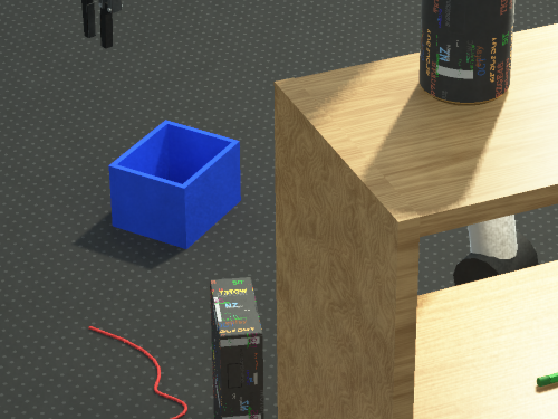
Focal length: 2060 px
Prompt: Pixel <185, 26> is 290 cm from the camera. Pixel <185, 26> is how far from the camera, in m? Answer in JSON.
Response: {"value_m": 2.9}

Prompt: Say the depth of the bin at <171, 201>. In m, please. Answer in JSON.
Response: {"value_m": 2.39}

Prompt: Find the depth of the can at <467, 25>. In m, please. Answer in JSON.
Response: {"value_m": 1.61}

